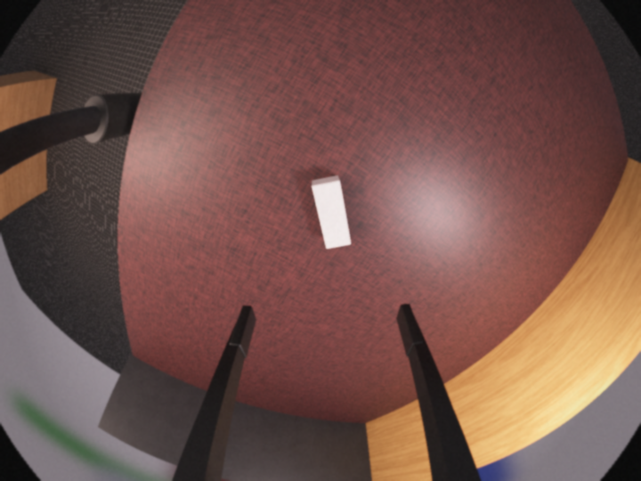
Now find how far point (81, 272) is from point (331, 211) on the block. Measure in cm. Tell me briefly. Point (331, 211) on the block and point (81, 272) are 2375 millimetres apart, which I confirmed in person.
Straight line: 237.5 cm.
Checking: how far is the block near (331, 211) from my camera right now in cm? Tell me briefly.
It's 30.5 cm away.
